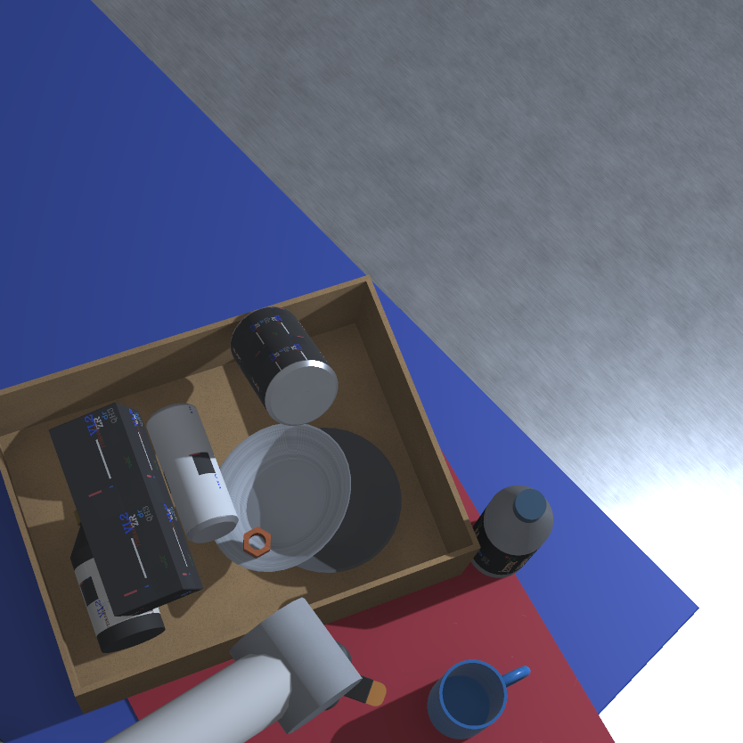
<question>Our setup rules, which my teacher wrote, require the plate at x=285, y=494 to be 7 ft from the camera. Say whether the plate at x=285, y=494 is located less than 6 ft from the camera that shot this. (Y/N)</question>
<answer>Y</answer>
